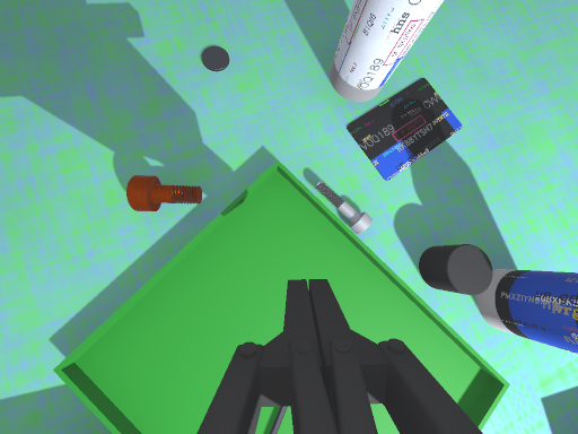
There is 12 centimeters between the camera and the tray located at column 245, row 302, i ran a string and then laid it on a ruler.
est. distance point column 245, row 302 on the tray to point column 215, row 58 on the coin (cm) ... 13.6
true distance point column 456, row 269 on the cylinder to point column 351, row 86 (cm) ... 10.9
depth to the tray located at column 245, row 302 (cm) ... 12
